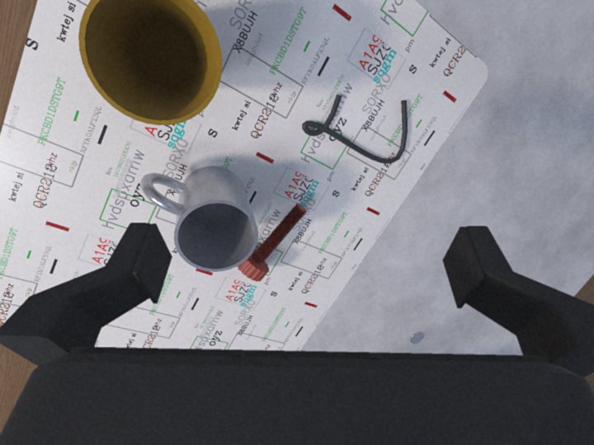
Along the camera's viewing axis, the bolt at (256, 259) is 0.387 m out.
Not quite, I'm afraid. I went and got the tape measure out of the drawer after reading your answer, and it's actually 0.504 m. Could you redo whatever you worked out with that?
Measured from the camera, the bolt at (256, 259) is 0.504 m away.
